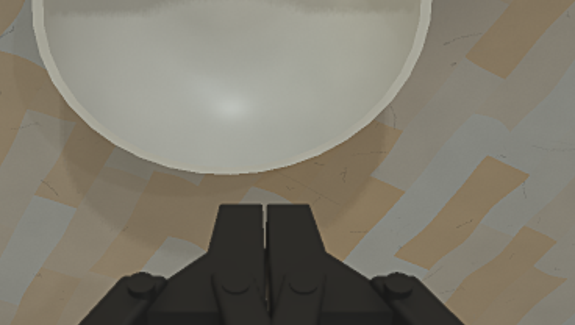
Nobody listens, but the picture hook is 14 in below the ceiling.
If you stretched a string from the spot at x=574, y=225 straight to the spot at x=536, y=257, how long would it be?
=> 0.8 in or so.
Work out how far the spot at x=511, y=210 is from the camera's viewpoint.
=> Looks like 14.1 in.
